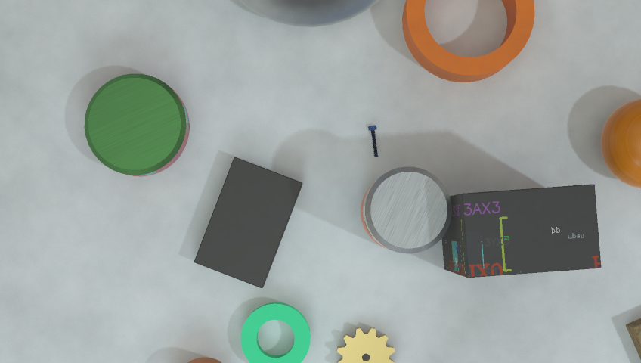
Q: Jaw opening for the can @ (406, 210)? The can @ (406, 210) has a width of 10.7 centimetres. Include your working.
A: Real size = 10.7 cm, as given
No estimate is needed, so the answer is 10.7 cm.
